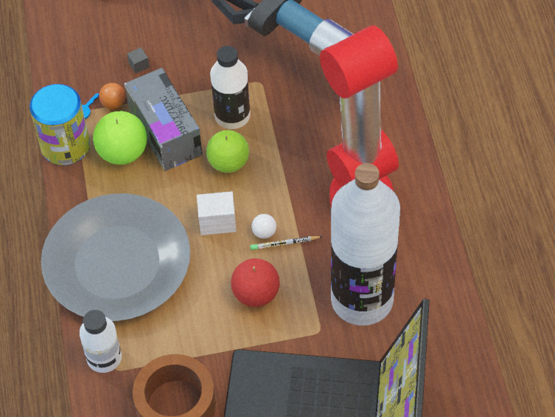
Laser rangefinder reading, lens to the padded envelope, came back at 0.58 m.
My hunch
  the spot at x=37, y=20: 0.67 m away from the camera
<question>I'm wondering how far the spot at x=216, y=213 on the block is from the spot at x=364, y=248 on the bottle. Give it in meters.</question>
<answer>approximately 0.3 m</answer>
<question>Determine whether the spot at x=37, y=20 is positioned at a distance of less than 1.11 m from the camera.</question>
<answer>no</answer>
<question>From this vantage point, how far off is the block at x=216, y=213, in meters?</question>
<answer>approximately 2.15 m</answer>
